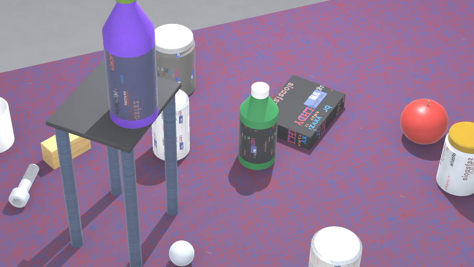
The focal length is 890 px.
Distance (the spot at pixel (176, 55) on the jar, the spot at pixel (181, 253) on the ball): 41.6 centimetres
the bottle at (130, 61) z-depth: 115.9 centimetres
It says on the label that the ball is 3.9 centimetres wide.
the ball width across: 3.9 centimetres
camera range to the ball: 138.4 centimetres
